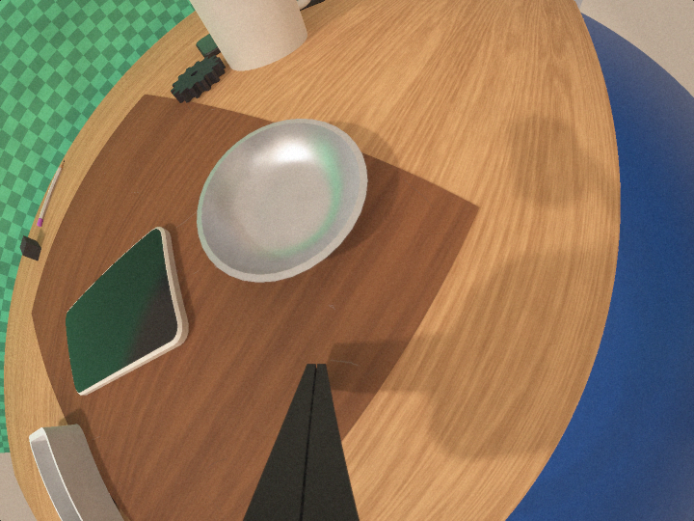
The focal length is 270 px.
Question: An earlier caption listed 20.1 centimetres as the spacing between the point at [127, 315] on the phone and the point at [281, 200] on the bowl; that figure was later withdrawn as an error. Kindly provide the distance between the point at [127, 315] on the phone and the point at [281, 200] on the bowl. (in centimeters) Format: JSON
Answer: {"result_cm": 11.8}

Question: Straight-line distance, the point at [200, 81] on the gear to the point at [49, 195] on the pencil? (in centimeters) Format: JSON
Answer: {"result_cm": 34.3}

